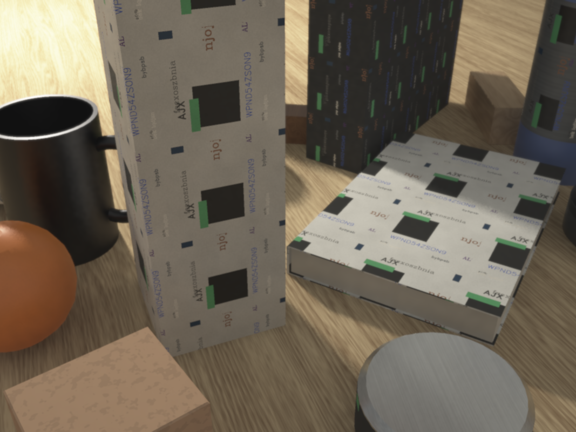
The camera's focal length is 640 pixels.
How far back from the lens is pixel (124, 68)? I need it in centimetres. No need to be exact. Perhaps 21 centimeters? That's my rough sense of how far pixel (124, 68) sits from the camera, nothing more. 28 centimeters
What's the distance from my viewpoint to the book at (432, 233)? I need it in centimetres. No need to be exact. 44 centimeters
